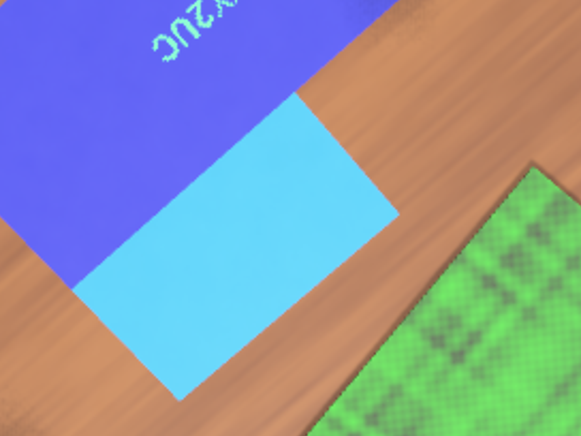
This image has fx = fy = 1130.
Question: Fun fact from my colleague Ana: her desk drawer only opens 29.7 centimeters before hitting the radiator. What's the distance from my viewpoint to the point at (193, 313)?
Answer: 15.2 centimeters

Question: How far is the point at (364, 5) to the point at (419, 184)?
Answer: 2.4 centimeters

